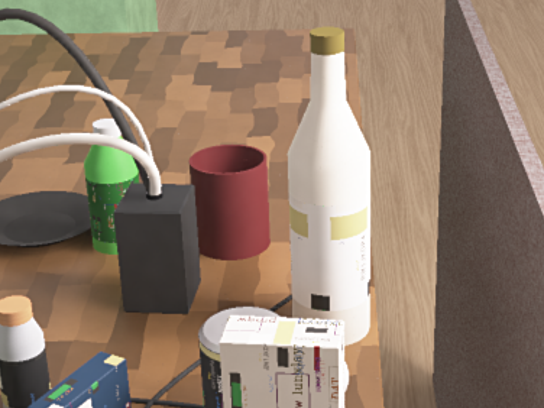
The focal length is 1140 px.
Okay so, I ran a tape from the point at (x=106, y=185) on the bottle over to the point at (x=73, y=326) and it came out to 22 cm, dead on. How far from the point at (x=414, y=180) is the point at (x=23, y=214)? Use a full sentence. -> The vector from the point at (x=23, y=214) to the point at (x=414, y=180) has a length of 260.7 cm.
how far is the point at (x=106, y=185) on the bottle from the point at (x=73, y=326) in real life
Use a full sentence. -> Measured point to point, the point at (x=106, y=185) on the bottle and the point at (x=73, y=326) are 22 cm apart.
